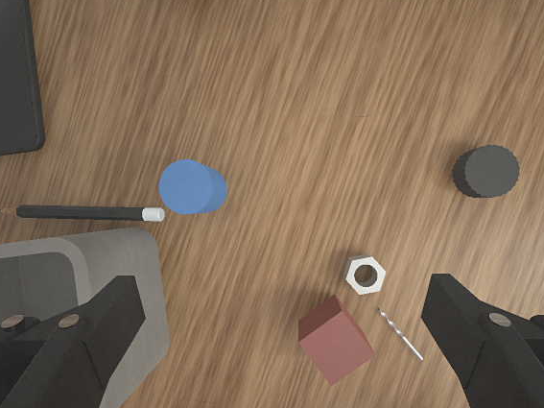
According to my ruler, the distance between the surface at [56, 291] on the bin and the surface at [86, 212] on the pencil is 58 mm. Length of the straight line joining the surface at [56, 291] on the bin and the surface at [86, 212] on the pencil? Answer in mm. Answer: 58
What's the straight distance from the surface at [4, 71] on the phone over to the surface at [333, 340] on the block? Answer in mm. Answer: 260
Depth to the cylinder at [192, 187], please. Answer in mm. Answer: 150
